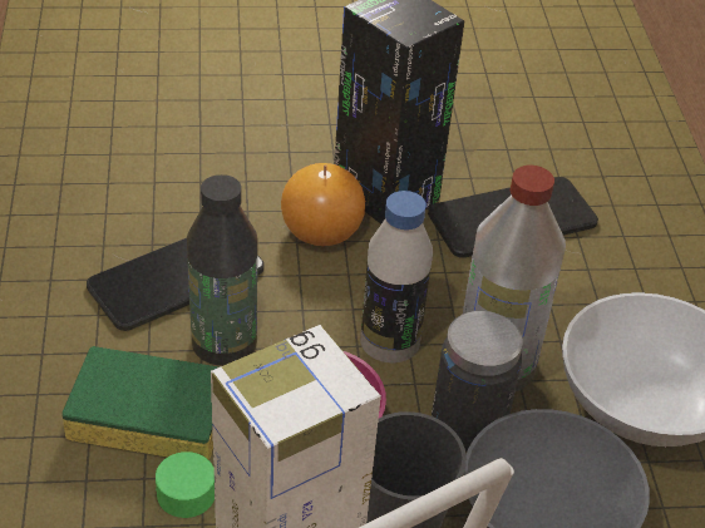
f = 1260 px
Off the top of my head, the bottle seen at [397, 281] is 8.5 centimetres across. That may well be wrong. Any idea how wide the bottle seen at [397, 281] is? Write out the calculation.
Distance from the camera ≈ 98.7 cm
Edges: (366, 272), (427, 280)
Span in pixels = sqrt((427 - 366)^2 + (280 - 272)^2) = 62 px
Real span = distance from the camera * span in pixels / focal length = 98.7 * 62 / 1260 = 4.9 cm
